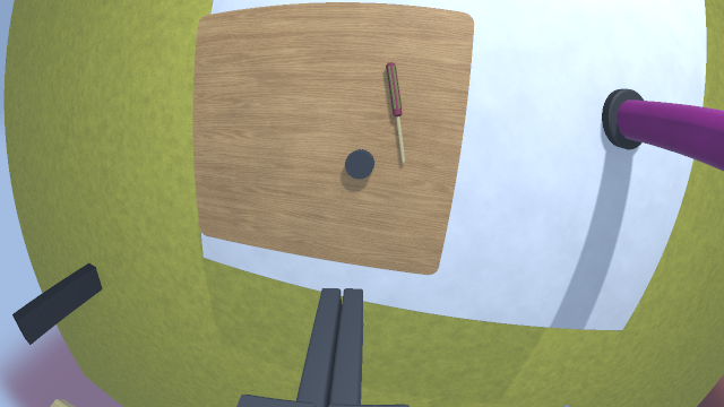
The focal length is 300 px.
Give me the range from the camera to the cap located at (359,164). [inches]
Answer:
15.5 inches
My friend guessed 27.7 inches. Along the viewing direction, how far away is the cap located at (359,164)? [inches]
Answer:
15.5 inches
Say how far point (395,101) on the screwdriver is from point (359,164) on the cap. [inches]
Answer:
3.7 inches
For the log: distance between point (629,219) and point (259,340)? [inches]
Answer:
72 inches
